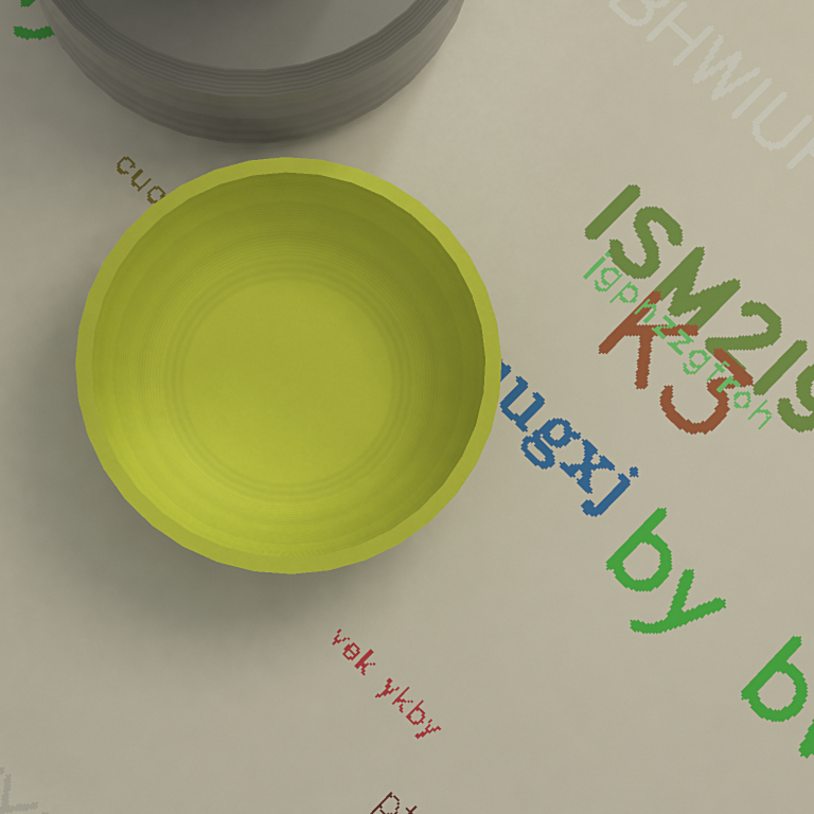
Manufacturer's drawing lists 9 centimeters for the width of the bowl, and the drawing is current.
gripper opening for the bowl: 9 centimeters
